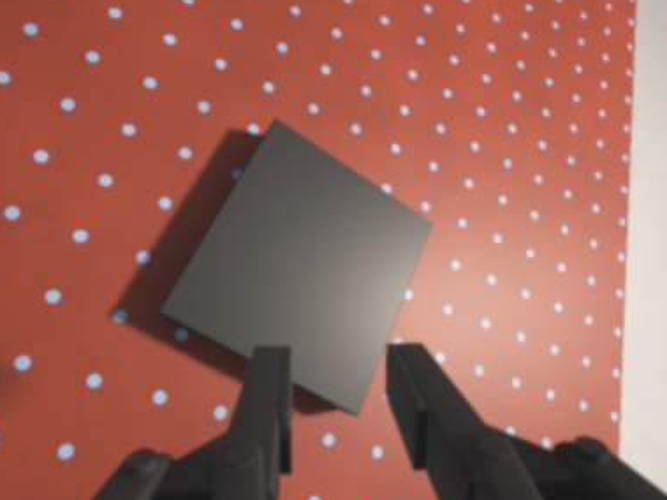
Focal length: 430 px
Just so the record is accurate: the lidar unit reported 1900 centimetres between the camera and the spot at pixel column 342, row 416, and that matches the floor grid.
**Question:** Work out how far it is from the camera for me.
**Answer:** I think there's been a mix-up: it looks like 23 centimetres, not 1900 centimetres.

